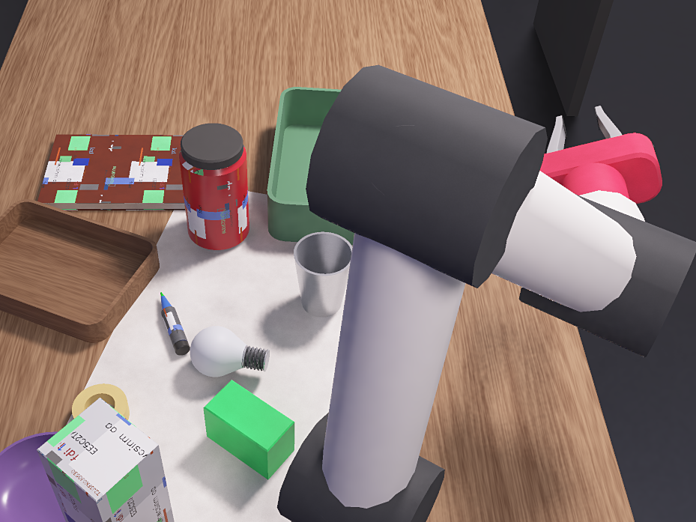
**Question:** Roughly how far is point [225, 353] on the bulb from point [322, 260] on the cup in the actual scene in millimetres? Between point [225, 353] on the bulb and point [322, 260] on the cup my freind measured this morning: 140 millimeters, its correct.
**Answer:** Straight line: 140 millimeters.

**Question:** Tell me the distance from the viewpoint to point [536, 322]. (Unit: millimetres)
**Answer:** The camera is 820 millimeters from point [536, 322].

